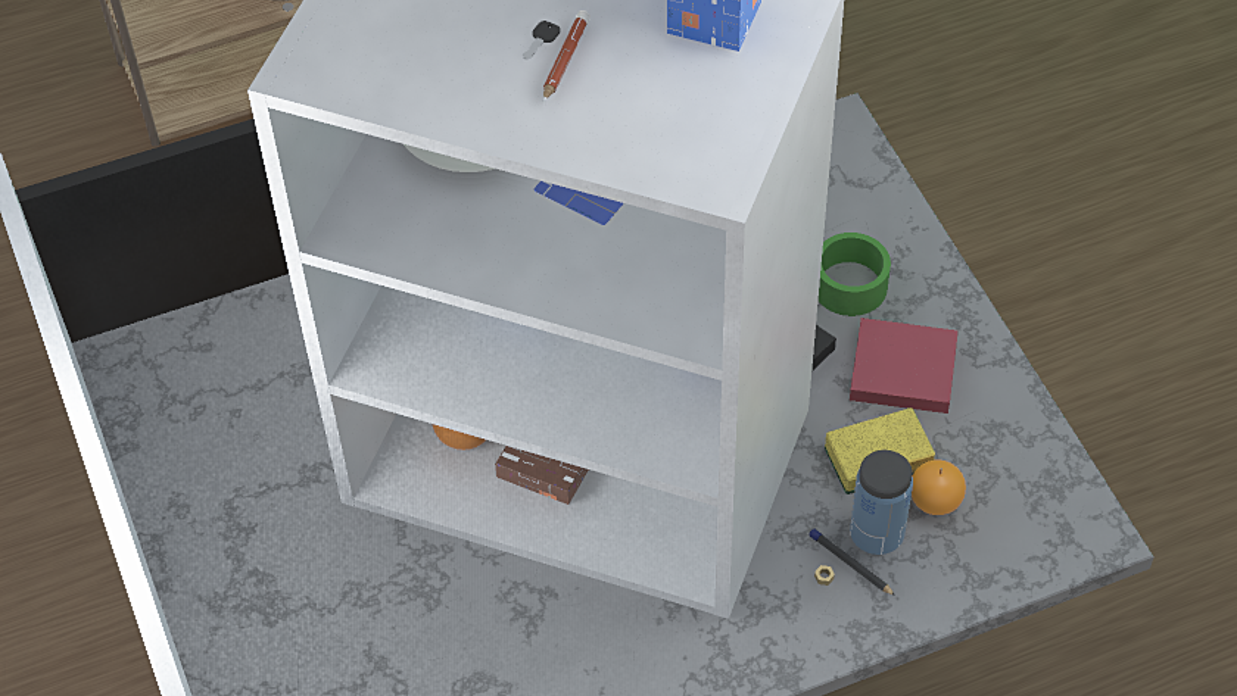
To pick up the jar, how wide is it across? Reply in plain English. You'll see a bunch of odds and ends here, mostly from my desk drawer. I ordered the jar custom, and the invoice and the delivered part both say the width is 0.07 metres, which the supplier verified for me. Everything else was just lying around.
0.07 metres wide.
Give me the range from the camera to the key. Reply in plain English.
It's 2.38 metres away.
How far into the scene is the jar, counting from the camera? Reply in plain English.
The camera is 2.85 metres from the jar.
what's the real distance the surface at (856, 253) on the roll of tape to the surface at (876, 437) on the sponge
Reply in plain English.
I get 0.33 metres.
